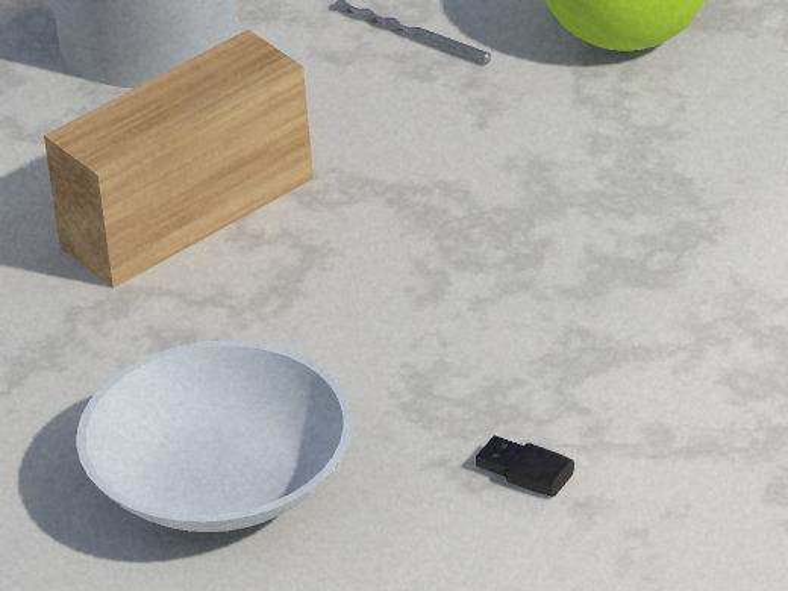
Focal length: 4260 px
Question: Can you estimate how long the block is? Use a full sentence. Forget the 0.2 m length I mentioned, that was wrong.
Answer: The true length of the block, not its pixel size, is 0.1 m.

